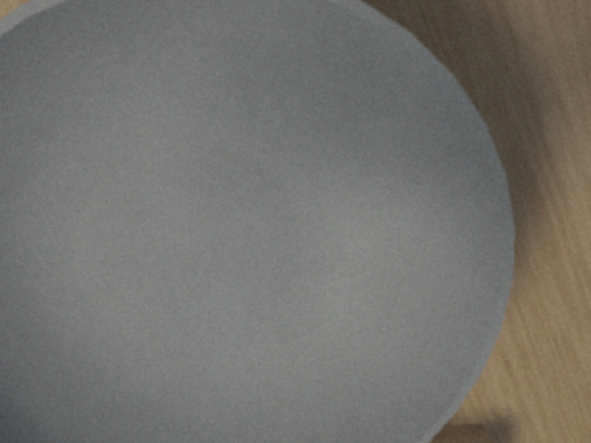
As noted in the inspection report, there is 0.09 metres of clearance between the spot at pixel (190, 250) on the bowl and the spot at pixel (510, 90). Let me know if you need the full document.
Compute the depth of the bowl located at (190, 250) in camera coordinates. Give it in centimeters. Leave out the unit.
20
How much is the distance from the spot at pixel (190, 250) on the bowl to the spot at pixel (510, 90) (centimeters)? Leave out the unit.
9
